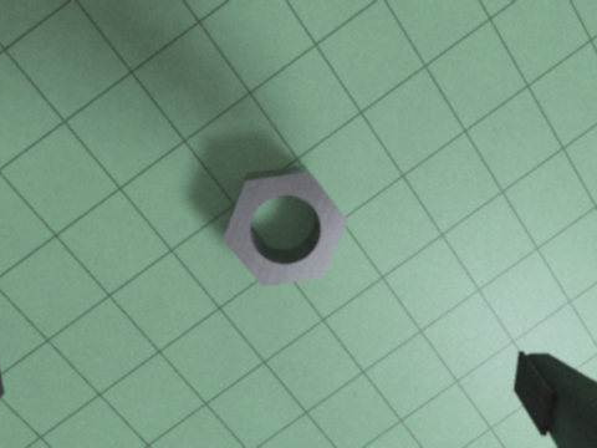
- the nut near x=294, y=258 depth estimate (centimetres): 17
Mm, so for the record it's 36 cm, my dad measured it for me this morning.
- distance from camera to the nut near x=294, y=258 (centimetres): 36
